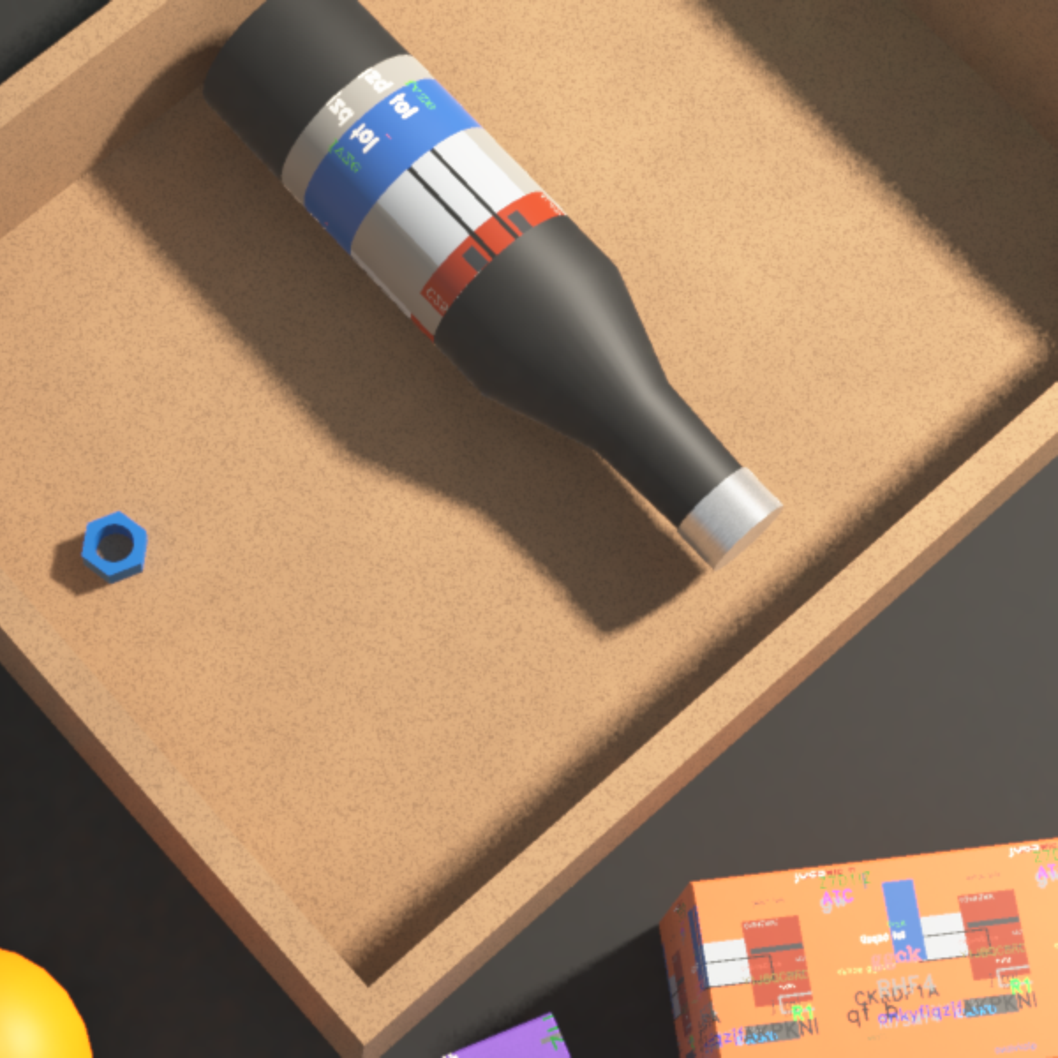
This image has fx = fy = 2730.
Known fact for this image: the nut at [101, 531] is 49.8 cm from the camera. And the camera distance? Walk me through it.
Distance from the camera ≈ 49.8 cm (your figure)
So the depth is 49.8 cm.
